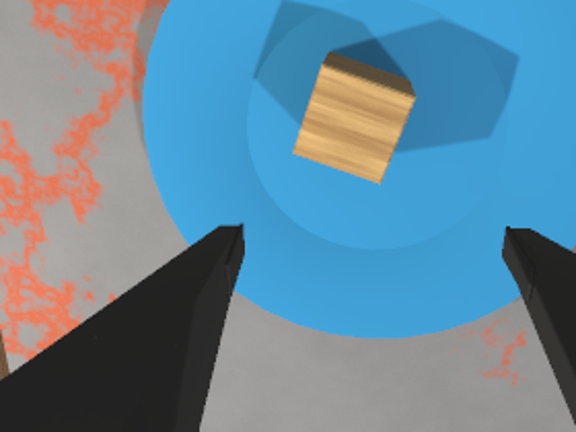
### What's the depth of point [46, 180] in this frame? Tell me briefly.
The depth of point [46, 180] is 10.8 inches.

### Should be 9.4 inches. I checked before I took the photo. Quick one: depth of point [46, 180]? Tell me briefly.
The camera is separated from point [46, 180] by 9.4 inches.

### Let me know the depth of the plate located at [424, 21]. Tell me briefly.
The plate located at [424, 21] is at a depth of 7.3 inches.

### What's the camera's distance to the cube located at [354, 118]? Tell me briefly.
The cube located at [354, 118] has a depth from the camera of 6.7 inches.

